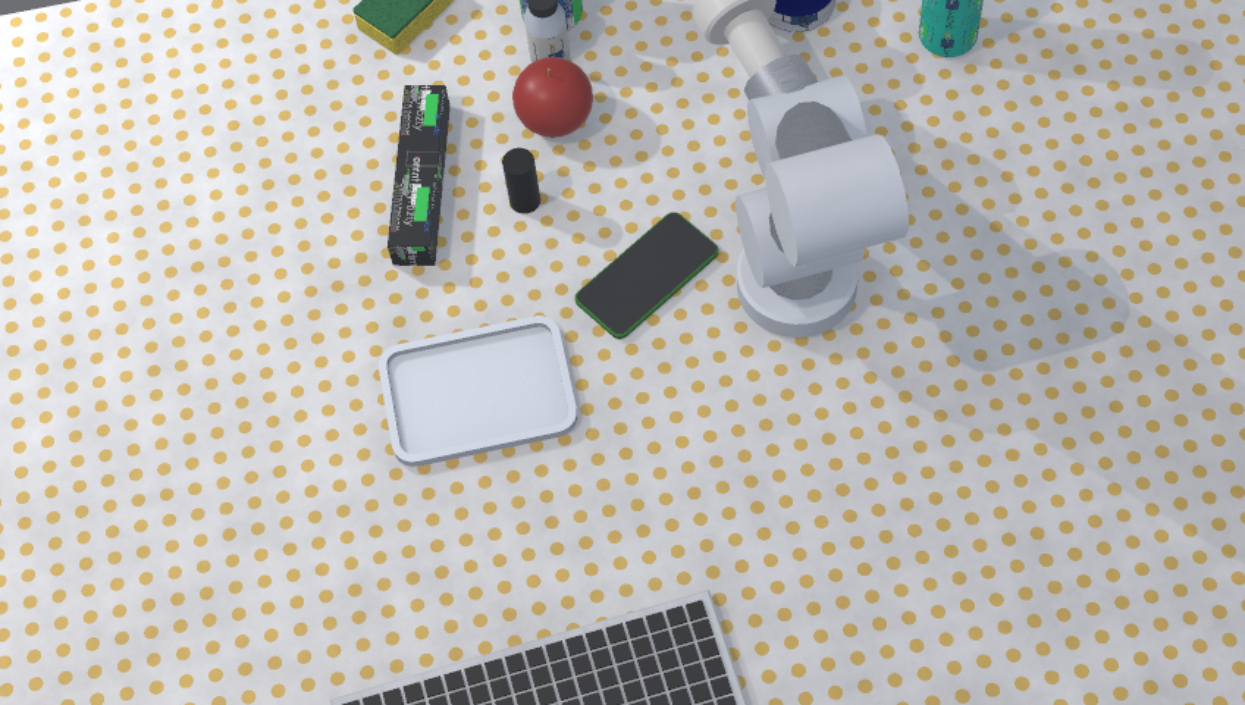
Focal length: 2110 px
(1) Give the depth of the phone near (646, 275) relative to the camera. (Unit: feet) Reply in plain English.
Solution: Depth: 6.9 ft.
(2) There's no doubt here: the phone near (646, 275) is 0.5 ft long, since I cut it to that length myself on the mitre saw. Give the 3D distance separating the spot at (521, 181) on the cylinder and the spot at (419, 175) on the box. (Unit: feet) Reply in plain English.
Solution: Straight line: 0.4 ft.
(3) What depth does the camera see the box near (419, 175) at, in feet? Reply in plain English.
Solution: 7.5 ft.
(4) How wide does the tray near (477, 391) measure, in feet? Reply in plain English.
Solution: 0.6 ft wide.
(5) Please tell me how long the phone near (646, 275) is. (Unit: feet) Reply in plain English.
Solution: It's 0.5 ft long.
